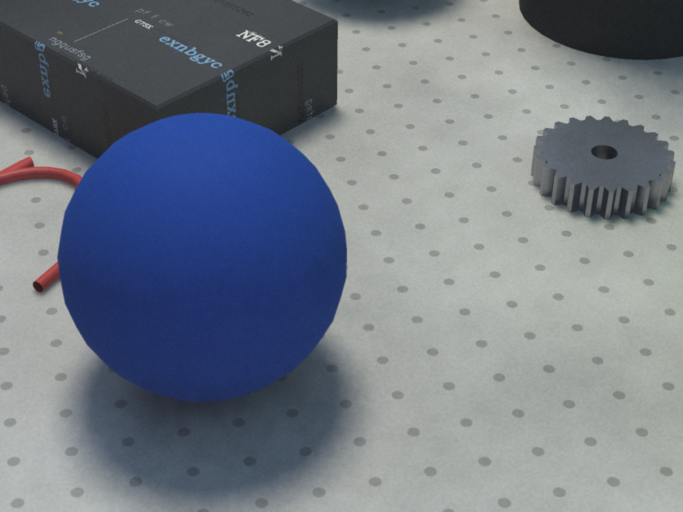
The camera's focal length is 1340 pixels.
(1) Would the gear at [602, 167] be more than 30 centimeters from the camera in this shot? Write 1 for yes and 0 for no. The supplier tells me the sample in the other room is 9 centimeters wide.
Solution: 1
